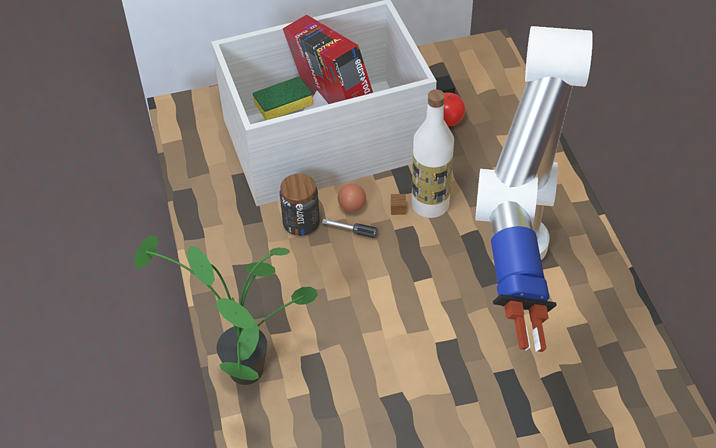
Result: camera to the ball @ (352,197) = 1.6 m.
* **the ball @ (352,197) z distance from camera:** 1.6 m
